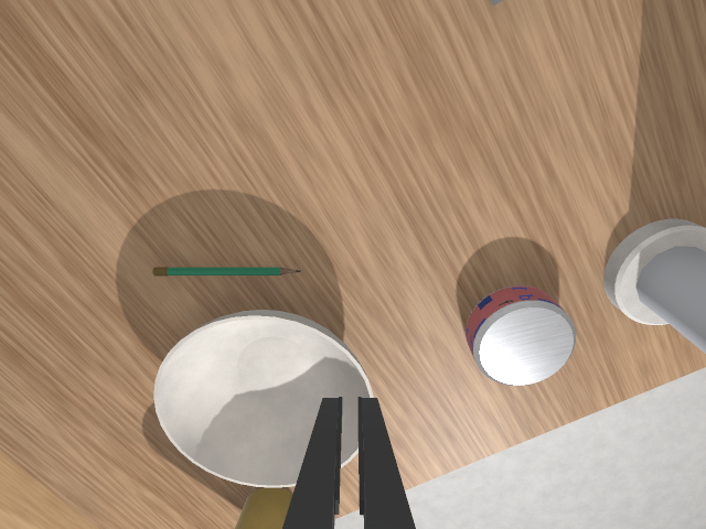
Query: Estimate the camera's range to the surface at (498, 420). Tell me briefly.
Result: About 42.4 cm.
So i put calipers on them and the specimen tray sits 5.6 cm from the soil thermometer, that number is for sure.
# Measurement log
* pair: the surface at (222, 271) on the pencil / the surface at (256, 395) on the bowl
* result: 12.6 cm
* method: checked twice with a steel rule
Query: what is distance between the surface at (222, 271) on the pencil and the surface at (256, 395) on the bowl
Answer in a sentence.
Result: I get 12.6 cm.
